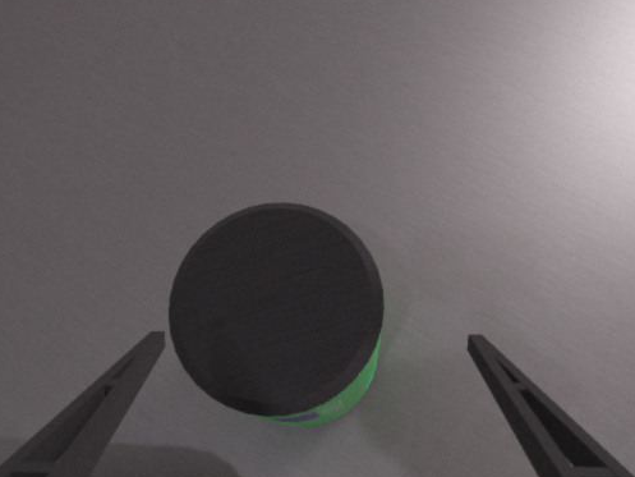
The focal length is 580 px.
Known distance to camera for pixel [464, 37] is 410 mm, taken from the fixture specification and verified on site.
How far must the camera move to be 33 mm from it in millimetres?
377
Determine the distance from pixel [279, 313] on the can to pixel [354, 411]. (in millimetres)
134
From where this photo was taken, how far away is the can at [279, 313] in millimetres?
222
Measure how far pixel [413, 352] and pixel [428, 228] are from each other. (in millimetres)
78
